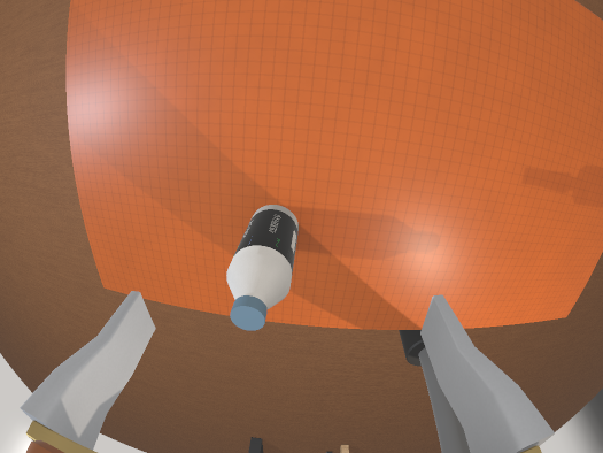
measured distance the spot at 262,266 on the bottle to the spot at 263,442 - 274.5 centimeters
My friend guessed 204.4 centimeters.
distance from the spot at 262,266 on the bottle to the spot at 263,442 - 274.5 centimeters
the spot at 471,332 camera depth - 136.6 centimeters
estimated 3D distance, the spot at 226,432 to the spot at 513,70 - 293.8 centimeters
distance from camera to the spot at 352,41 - 27.1 centimeters
